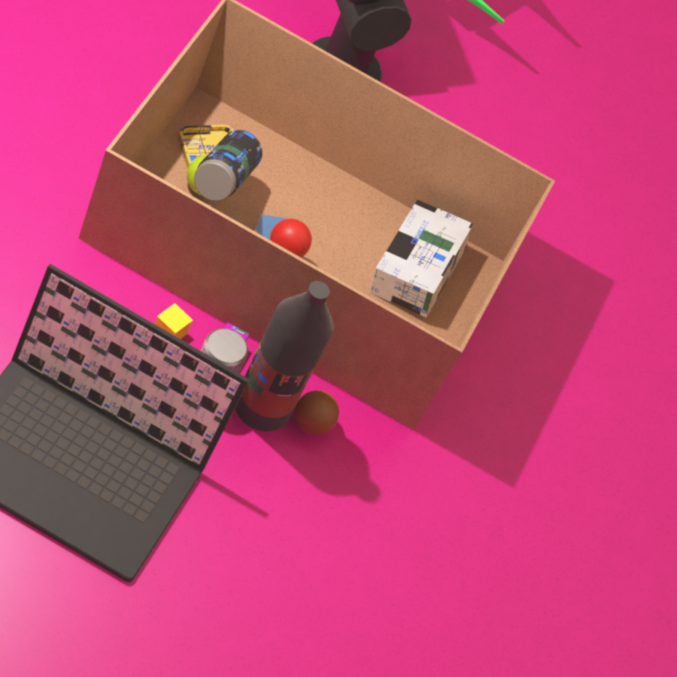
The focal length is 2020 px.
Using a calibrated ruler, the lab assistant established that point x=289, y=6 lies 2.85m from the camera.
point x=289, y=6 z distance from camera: 2.85m.
